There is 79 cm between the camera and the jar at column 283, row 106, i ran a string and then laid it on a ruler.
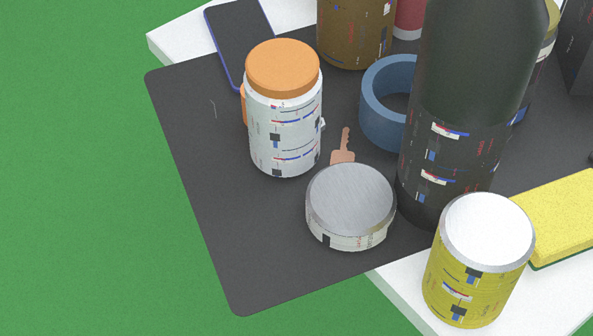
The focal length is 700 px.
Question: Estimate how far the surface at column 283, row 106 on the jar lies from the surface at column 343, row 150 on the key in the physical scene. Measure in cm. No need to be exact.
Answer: 16 cm

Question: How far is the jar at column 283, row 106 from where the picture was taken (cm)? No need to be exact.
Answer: 79 cm

